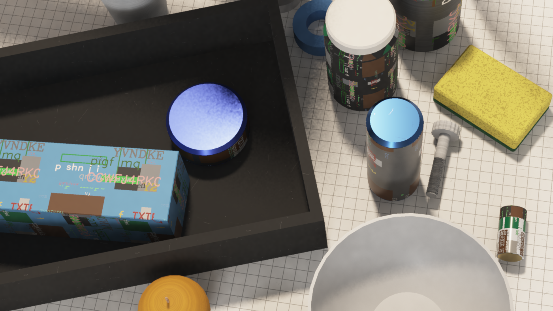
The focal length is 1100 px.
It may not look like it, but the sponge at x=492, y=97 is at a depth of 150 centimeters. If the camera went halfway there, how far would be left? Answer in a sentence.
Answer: Going by the figure you gave, it's 75 centimeters.
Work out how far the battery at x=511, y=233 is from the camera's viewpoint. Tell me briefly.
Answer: 141.9 centimeters.
